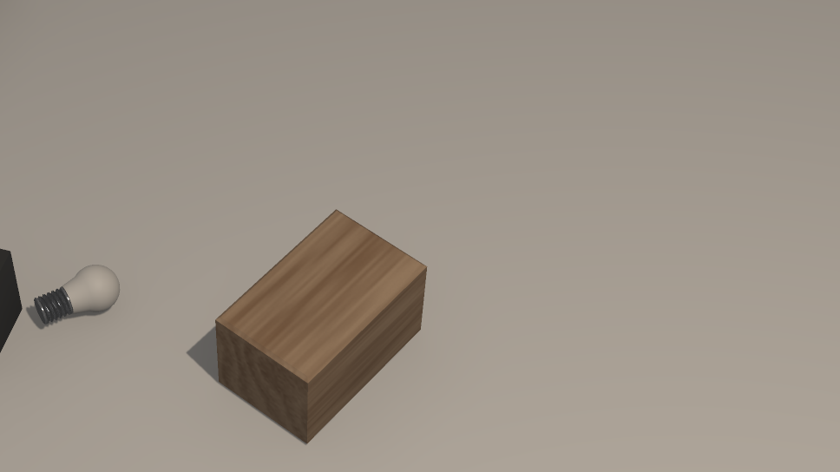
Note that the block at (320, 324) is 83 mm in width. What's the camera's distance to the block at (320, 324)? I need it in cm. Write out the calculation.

Real span: about 8.3 cm (from the question)
Edge pixels: (244, 398), (395, 247)
Span in the image = sqrt((395 - 244)^2 + (398 - 247)^2) = 214 px
Focal length: about 1690 px
Depth = focal length * real span / span in the image = 1690 * 8.3 / 214 = 65.5 cm
